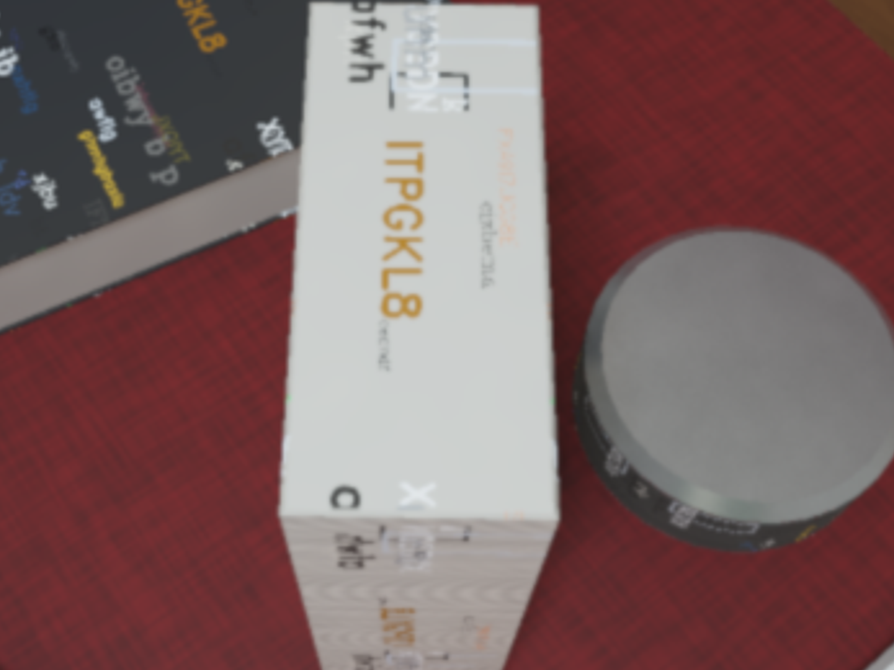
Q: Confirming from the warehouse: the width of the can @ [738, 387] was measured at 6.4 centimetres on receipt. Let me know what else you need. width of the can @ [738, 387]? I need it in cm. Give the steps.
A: Actual size ≈ 6.4 cm (as stated)
There's nothing to calculate: the width is 6.4 cm.
